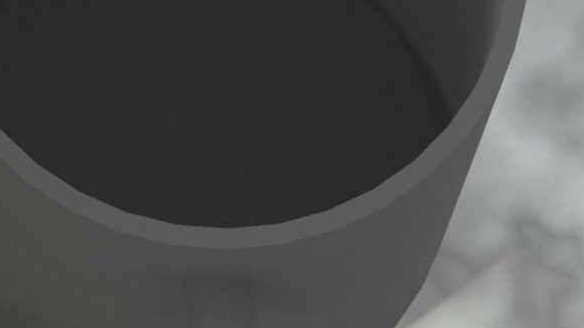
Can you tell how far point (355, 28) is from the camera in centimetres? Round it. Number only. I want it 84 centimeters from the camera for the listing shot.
70
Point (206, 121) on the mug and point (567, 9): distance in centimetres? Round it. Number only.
7
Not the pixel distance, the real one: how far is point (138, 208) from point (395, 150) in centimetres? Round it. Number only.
4
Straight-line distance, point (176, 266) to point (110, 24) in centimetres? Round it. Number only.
12
